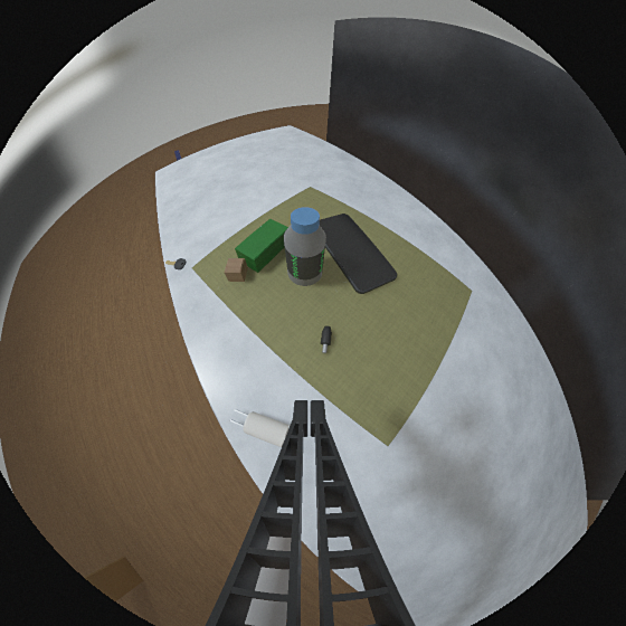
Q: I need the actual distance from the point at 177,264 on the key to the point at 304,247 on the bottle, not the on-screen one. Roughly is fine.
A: Straight line: 23 cm.
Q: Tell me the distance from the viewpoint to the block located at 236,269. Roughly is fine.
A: About 27 cm from the camera.
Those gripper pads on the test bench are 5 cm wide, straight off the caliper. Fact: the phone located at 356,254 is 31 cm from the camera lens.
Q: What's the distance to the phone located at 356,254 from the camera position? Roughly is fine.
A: 31 cm from the camera.
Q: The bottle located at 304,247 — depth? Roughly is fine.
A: The depth is 23 cm.
